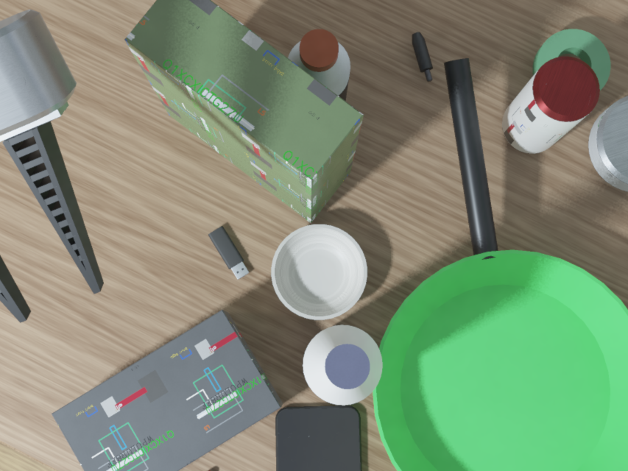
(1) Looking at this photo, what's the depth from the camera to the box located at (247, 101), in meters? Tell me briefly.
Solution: Roughly 0.69 m from the viewpoint.
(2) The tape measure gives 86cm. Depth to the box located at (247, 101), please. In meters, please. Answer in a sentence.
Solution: The camera is 0.86 m from the box located at (247, 101).
